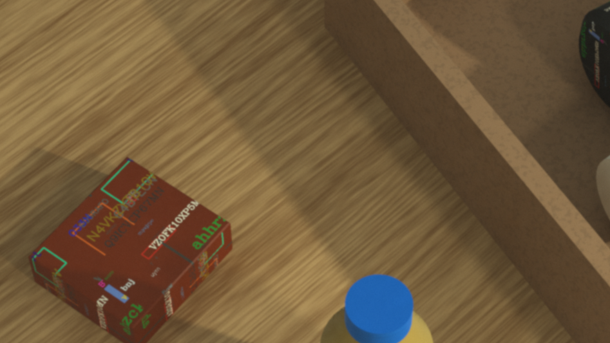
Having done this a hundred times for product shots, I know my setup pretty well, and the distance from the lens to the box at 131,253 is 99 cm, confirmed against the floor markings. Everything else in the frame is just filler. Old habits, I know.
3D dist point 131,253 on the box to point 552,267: 23.9 cm
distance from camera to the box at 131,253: 99 cm
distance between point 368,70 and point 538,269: 18.1 cm
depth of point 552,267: 96.9 cm
